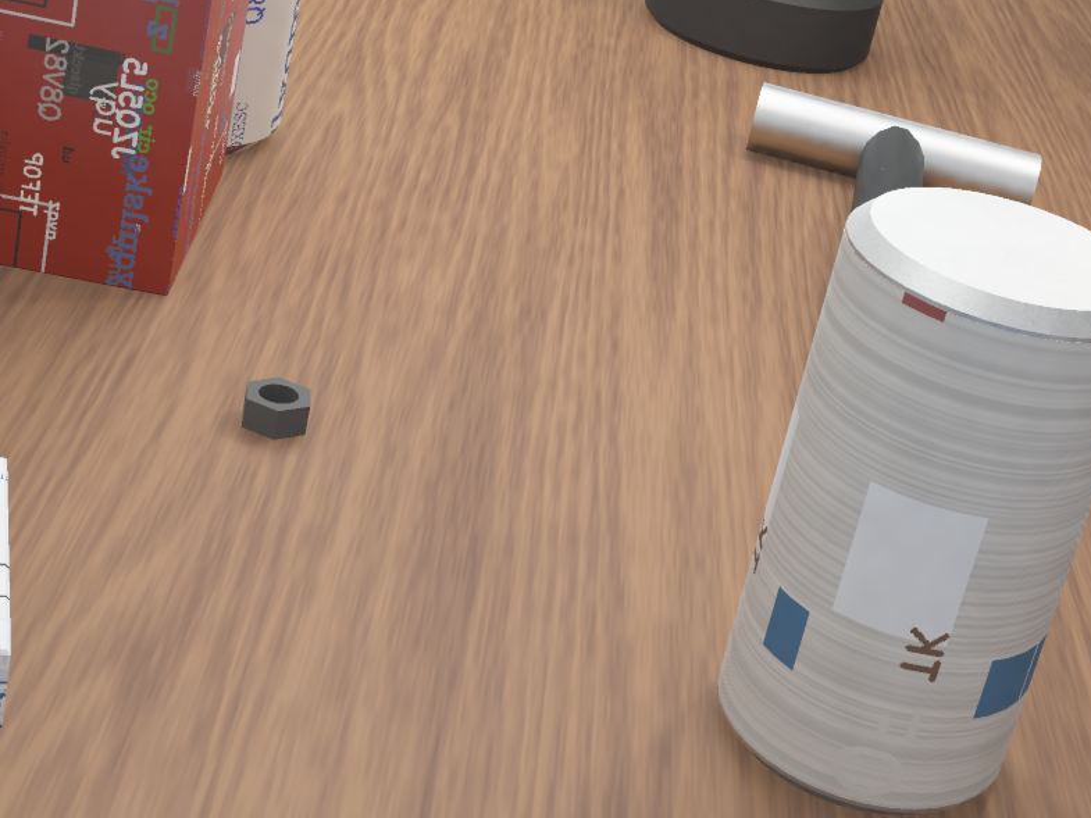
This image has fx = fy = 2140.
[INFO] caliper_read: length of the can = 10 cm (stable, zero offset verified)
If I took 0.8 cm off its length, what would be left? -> That would be 9.2 cm.
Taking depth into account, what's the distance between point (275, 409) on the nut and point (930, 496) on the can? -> Straight line: 14.5 cm.
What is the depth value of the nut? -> It's 40.6 cm away.
